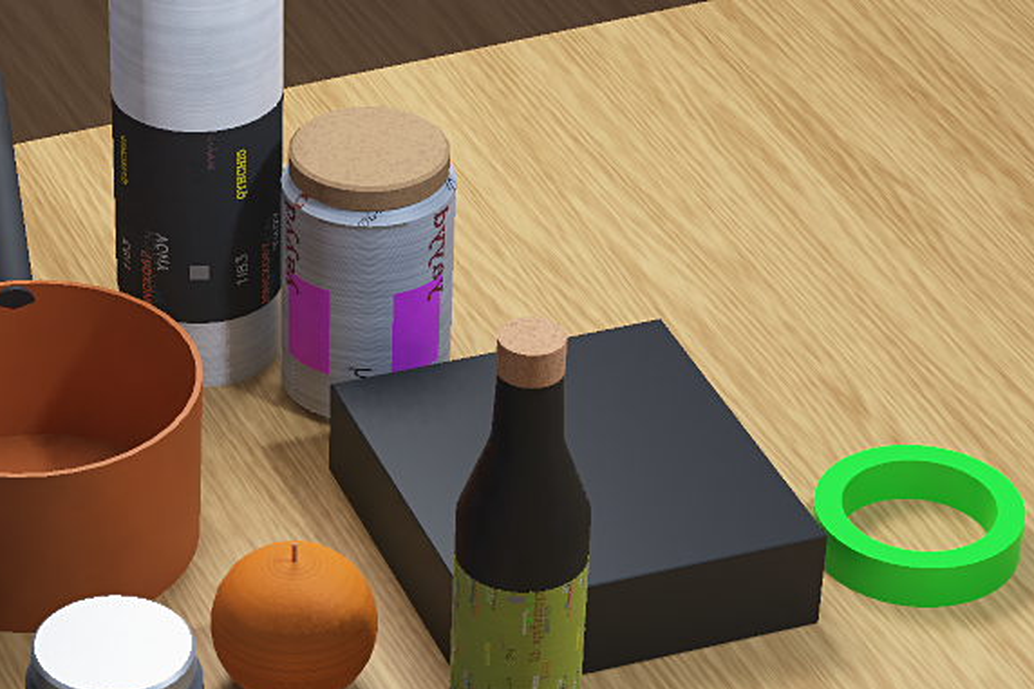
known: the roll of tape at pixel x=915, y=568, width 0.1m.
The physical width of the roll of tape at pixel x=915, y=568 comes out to 0.1m.
